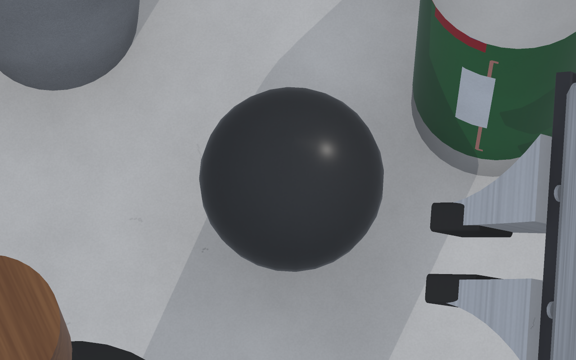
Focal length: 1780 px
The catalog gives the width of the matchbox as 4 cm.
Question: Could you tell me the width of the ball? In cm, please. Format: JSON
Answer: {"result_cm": 6.5}

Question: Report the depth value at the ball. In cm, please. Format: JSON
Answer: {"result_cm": 60.9}

